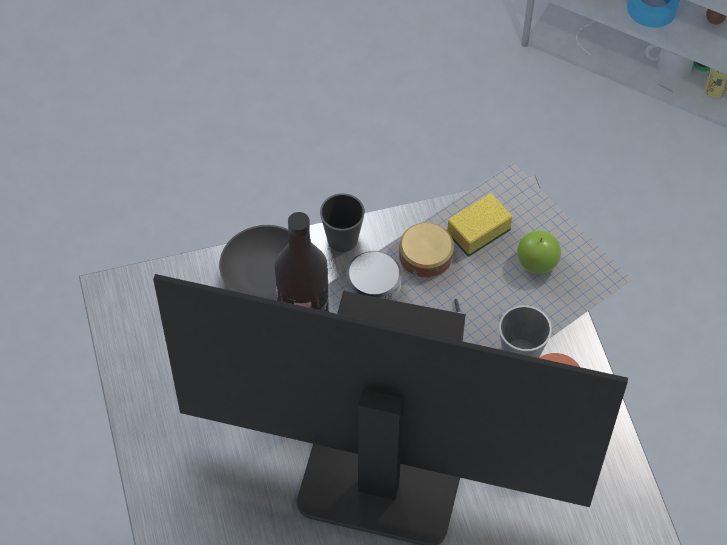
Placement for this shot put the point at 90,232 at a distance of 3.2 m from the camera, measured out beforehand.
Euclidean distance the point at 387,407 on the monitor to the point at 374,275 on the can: 0.4 m.
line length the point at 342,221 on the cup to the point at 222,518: 0.5 m.
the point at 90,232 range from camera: 3.2 m.
